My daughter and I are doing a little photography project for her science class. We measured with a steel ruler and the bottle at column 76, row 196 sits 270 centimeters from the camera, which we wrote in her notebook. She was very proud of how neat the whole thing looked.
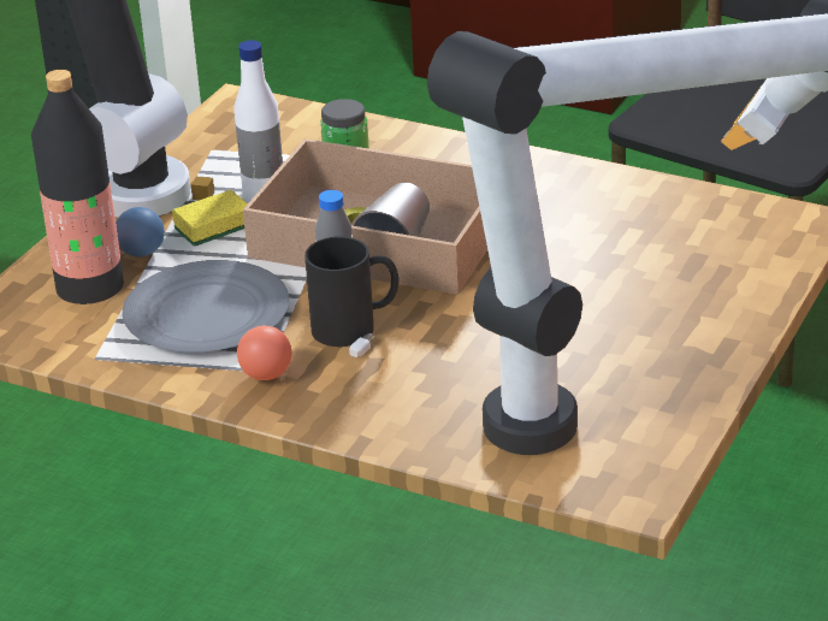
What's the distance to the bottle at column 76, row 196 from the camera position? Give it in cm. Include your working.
Depth = 270.0 cm (your figure)
There's nothing to calculate: the depth is 270.0 cm.
